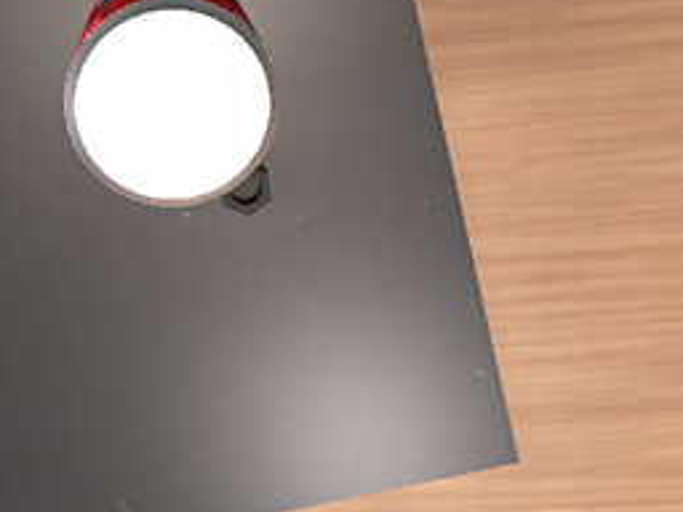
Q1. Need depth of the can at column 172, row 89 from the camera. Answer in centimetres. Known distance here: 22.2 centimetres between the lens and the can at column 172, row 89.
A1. 22.2 centimetres

